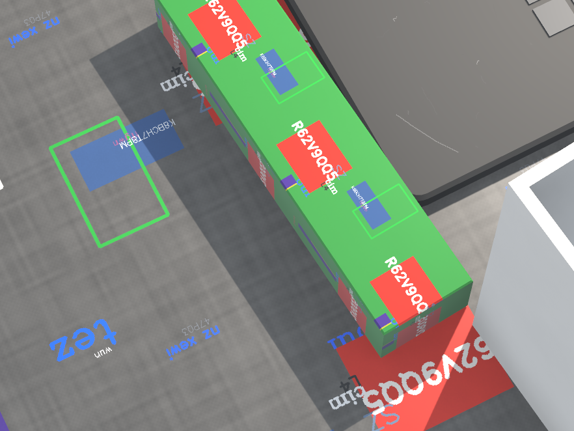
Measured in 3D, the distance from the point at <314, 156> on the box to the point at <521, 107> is 104 mm.
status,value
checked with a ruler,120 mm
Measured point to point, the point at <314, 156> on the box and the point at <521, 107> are 120 mm apart.
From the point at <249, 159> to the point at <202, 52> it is 62 mm.
